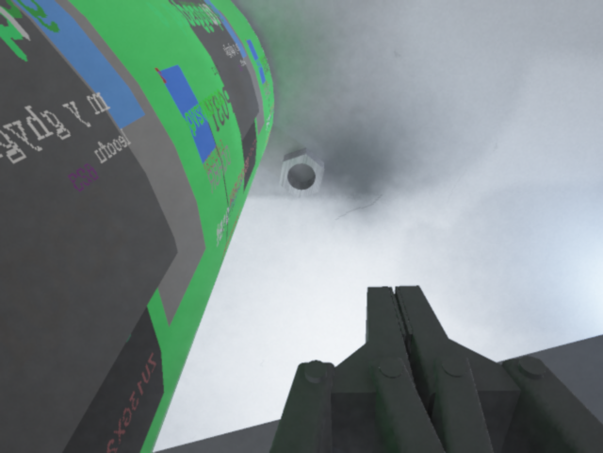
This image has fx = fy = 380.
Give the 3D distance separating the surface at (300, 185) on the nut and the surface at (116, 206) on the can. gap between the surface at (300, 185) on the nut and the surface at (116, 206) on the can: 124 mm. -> 124 mm.
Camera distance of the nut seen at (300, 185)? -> About 153 mm.
